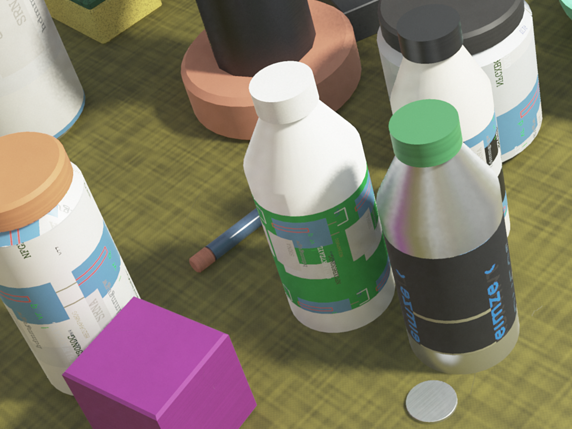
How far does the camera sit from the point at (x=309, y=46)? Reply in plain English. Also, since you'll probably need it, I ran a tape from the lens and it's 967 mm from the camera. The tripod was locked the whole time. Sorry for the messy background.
The stated value is 967 mm.
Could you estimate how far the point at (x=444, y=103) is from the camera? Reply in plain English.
The depth is 654 mm.
